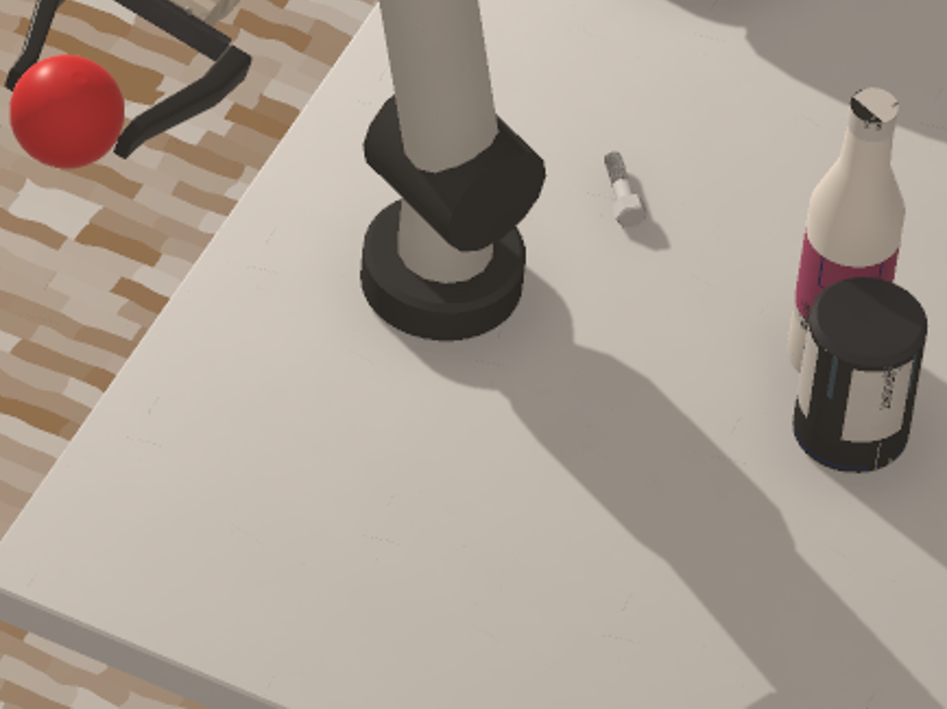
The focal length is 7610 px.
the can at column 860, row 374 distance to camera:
4.72 meters.
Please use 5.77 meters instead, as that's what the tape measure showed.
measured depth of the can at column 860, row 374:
5.77 meters.
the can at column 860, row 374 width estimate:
0.09 meters.
